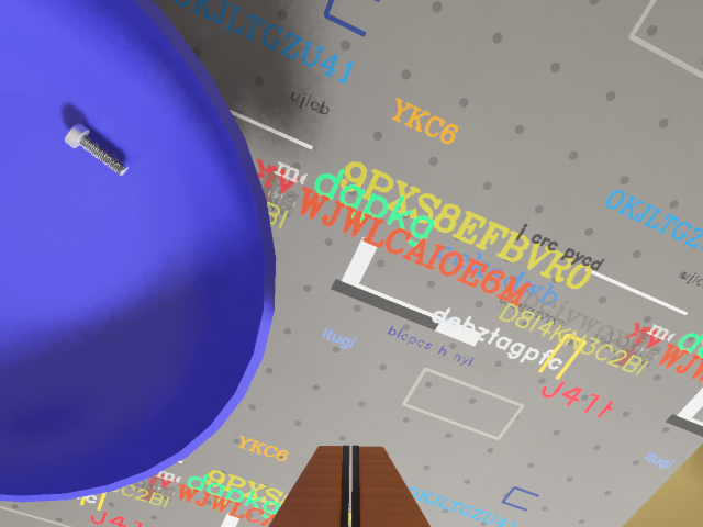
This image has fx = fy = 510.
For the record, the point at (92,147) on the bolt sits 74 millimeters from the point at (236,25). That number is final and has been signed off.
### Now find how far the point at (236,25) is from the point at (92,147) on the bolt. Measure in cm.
7.4 cm

